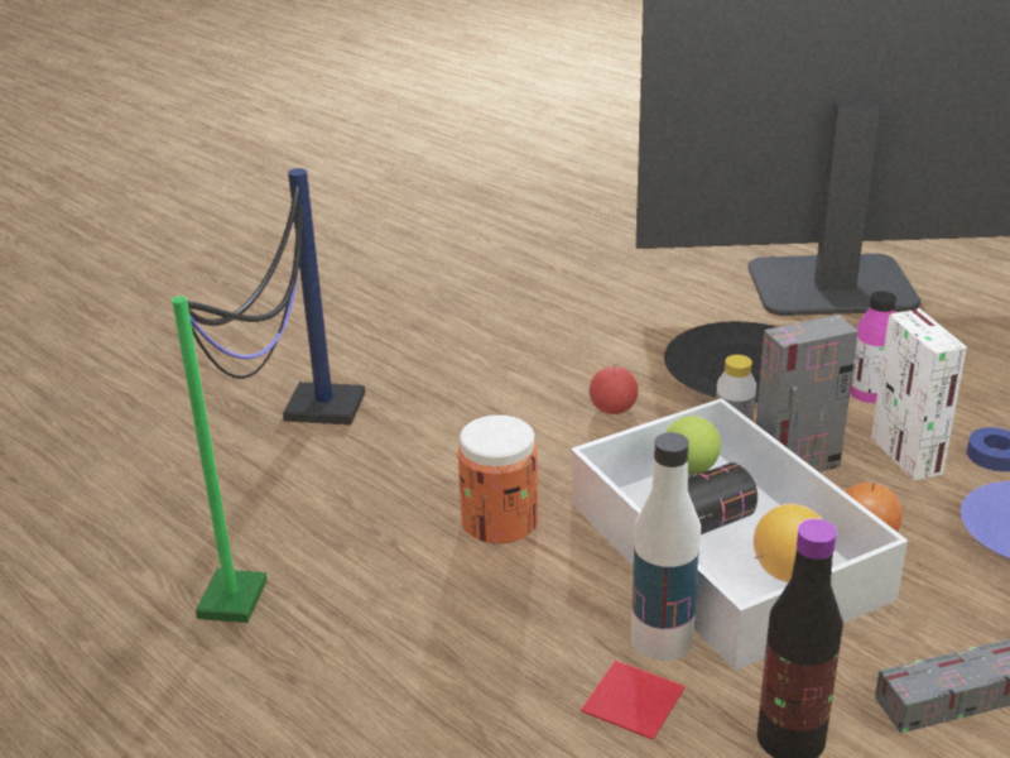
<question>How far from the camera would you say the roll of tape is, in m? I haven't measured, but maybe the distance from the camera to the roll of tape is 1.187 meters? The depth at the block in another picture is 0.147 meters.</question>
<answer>1.477 m</answer>
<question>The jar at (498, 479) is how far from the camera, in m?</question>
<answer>1.327 m</answer>
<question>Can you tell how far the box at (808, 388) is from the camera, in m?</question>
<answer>1.404 m</answer>
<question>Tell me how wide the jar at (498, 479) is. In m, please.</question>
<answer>0.081 m</answer>
